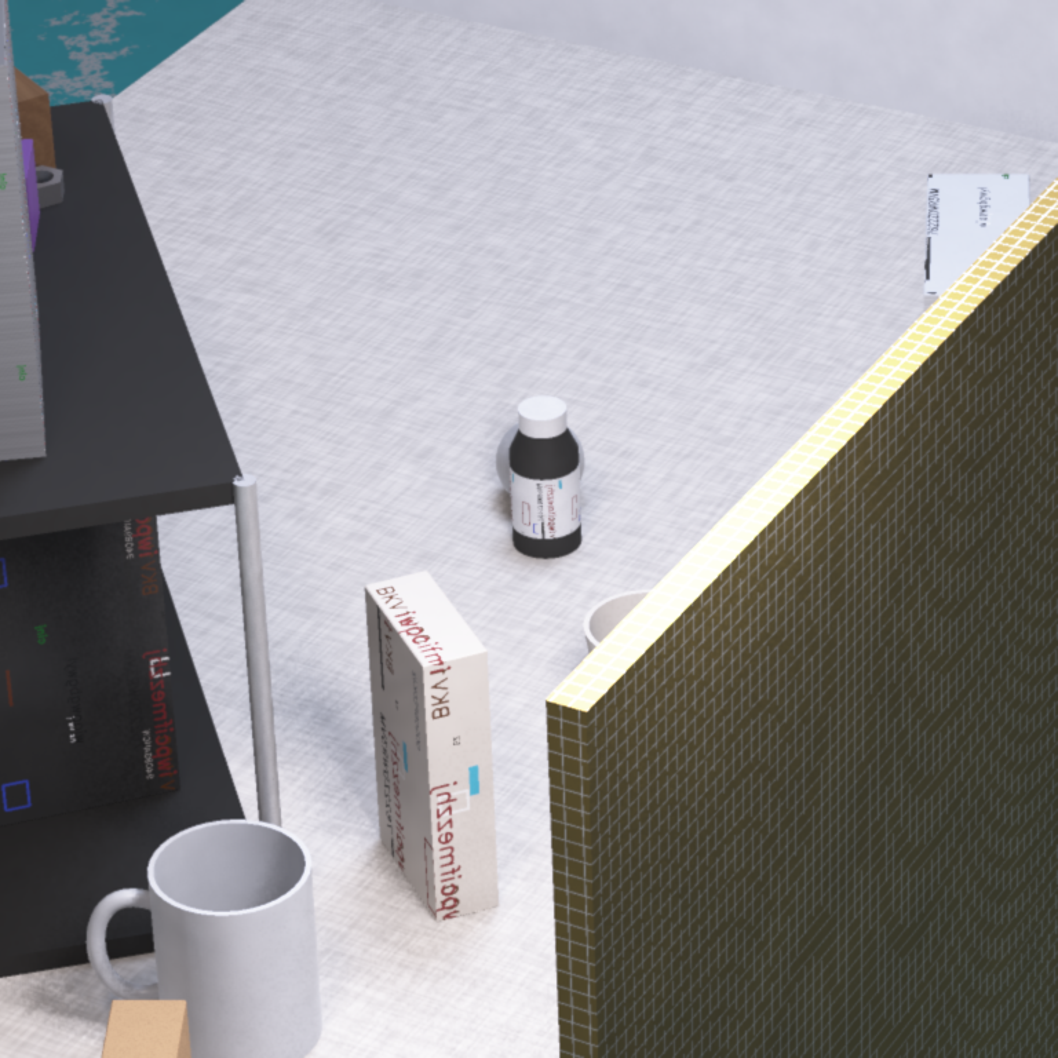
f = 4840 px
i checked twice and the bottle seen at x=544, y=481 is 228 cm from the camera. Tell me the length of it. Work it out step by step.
Depth = 228.0 cm (as stated)
Edges: (541, 396), (548, 558)
Size in the image = √((548 − 541)² + (558 − 396)²) = 162 px
Real size = depth × size in the image / focal length = 228.0 × 162 / 4840 = 7.6 cm
